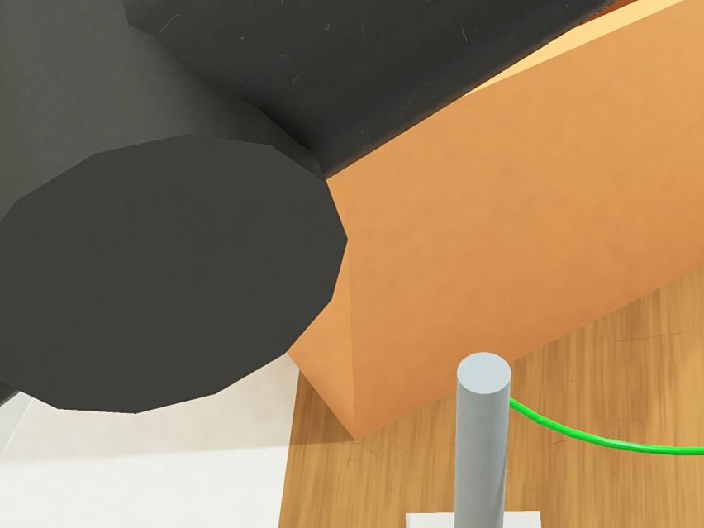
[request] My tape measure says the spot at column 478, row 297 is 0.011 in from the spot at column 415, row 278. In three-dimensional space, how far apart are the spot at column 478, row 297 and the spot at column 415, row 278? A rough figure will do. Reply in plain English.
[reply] I think there's been a mix-up: it looks like 2 in, not 0.011 in.
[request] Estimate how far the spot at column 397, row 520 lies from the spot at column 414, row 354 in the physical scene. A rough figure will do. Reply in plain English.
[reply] Straight line: 3 in.
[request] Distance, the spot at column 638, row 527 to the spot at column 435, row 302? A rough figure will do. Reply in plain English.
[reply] Approximately 6 in.
